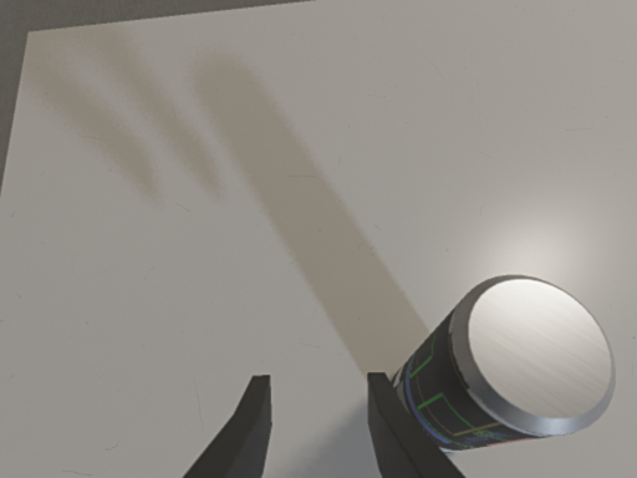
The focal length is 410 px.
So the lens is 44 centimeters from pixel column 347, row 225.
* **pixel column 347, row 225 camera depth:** 44 centimeters
